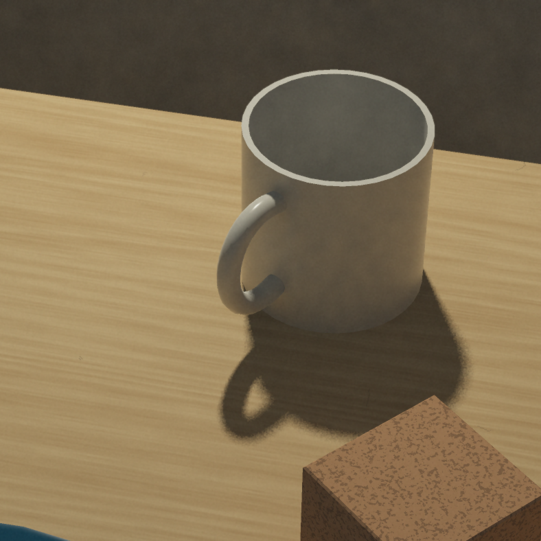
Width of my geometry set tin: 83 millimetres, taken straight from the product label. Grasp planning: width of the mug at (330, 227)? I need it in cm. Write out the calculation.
Depth: about 80.6 cm
Edge pixels: (241, 185), (427, 217)
Apparent size = sqrt((427 - 241)^2 + (217 - 185)^2) = 189 px
Focal length: about 1880 px
Real size = depth * apparent size / focal length = 80.6 * 189 / 1880 = 8.1 cm
